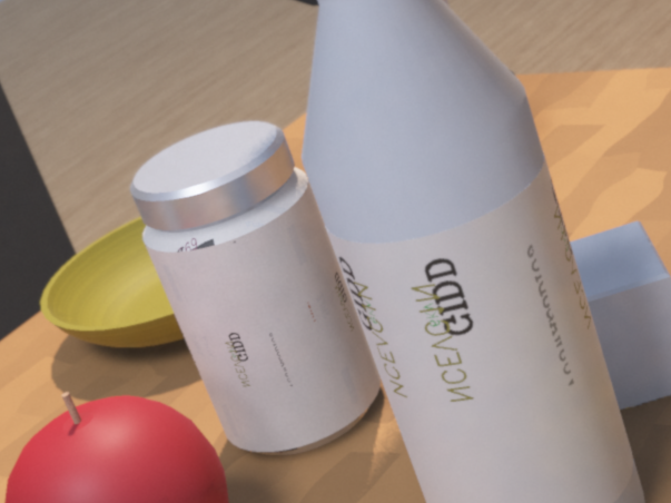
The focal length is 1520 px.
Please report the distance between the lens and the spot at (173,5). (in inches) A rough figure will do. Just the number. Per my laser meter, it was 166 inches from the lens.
166
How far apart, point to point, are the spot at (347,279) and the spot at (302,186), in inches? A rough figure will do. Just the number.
4
